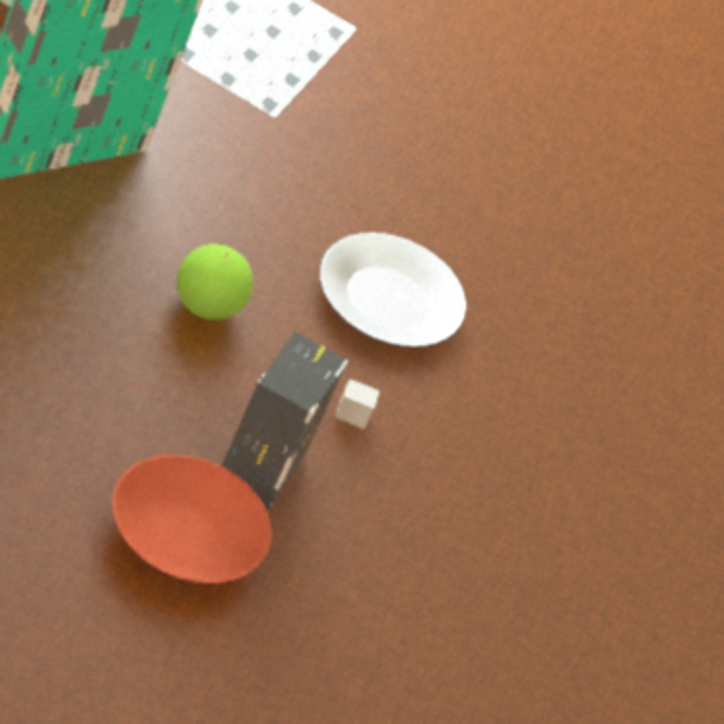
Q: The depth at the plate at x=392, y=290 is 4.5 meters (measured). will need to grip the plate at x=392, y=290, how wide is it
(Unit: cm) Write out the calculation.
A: Depth ≈ 450.0 cm (as stated)
Edges: (328, 256), (458, 321)
Span in the image = √((458 − 328)² + (321 − 256)²) = 145 px
Focal length ≈ 4080 px
Actual span = depth × span in the image / focal length = 450.0 × 145 / 4080 = 16.0 cm
